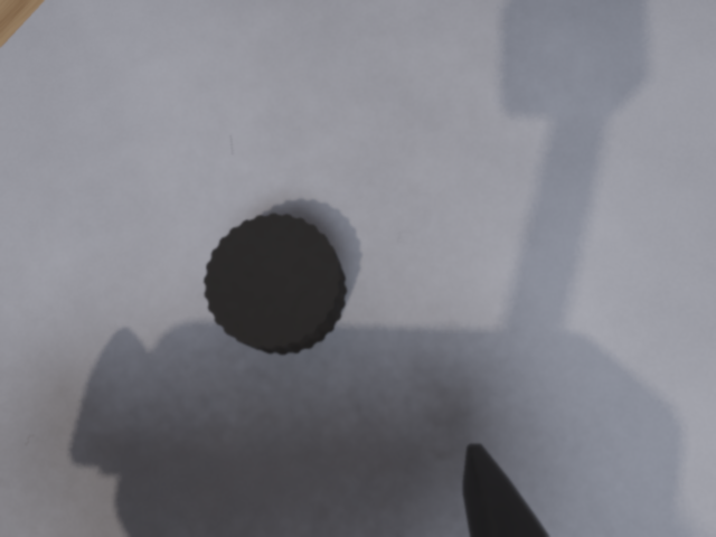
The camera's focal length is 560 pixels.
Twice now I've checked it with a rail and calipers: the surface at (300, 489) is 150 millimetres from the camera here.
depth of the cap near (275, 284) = 147 millimetres
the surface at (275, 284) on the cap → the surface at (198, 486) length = 59 millimetres
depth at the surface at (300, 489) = 150 millimetres
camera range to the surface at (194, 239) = 171 millimetres
